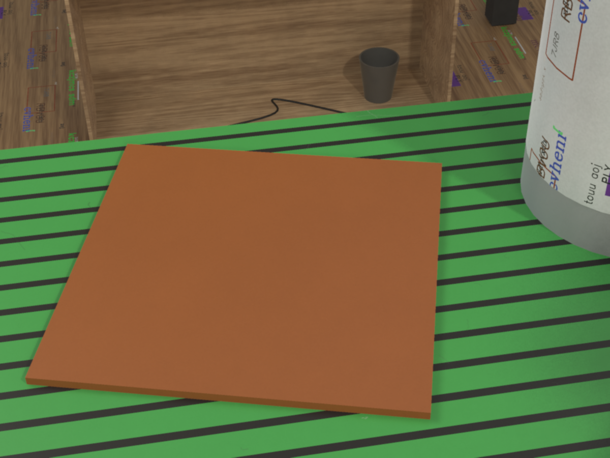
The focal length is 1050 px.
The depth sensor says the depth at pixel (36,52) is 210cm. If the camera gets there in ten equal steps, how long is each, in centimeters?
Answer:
21
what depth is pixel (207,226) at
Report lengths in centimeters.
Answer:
31.8
